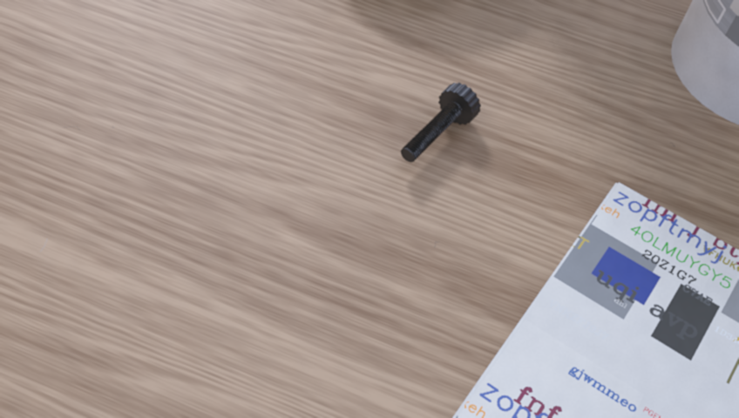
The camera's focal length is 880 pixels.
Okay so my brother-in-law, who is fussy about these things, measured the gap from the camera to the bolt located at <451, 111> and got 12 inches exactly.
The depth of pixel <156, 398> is 10 inches.
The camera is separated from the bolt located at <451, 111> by 12 inches.
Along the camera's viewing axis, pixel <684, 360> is 10 inches out.
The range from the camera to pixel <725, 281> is 11 inches.
